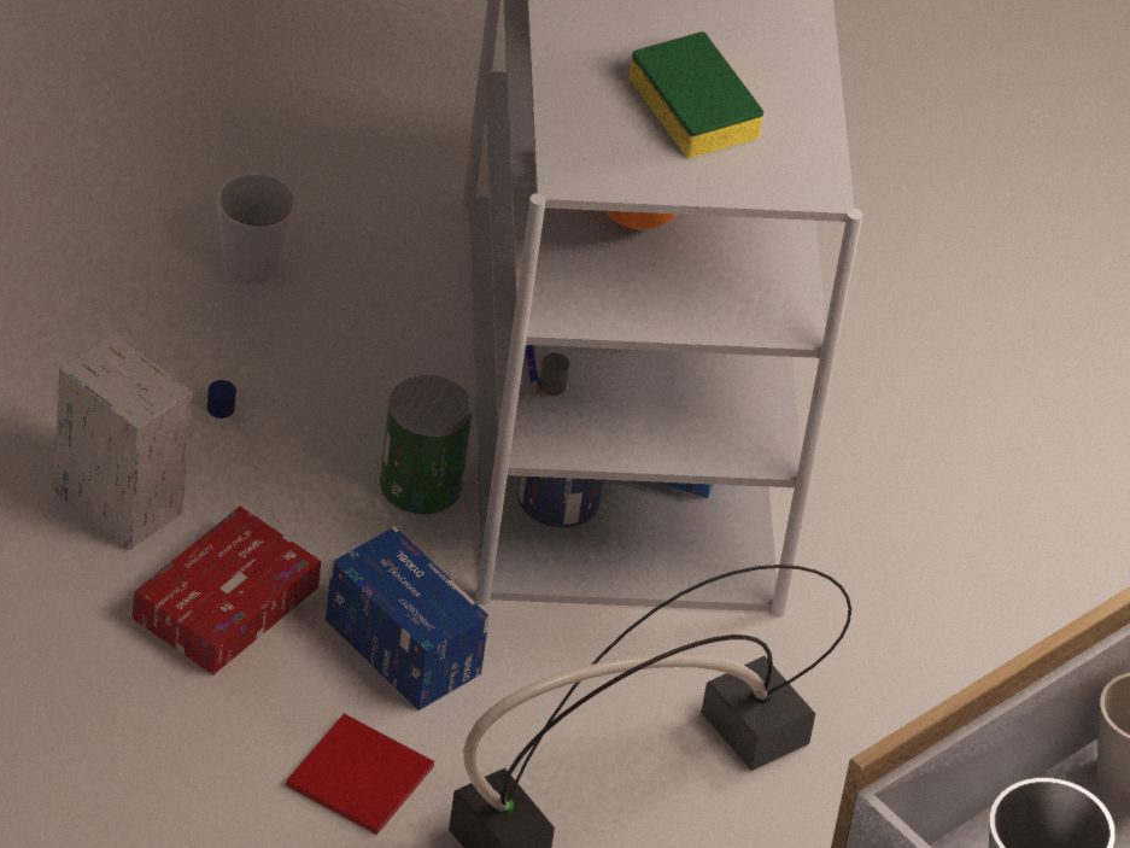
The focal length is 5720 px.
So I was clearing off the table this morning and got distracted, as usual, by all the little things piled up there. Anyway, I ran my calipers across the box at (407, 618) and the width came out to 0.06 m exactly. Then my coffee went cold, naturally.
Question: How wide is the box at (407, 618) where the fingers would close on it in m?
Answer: 0.06 m

